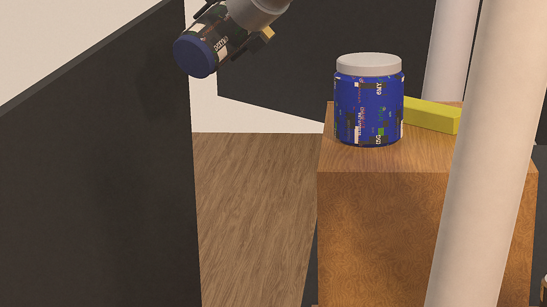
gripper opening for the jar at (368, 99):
8 cm
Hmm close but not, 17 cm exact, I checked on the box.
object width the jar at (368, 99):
17 cm
